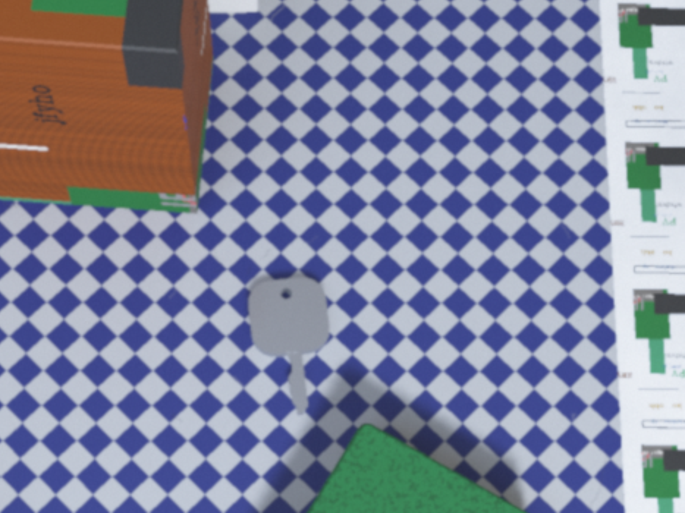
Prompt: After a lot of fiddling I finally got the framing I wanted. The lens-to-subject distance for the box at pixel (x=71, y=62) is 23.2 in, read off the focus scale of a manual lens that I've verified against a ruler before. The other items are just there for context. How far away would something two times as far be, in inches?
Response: 46.4 in

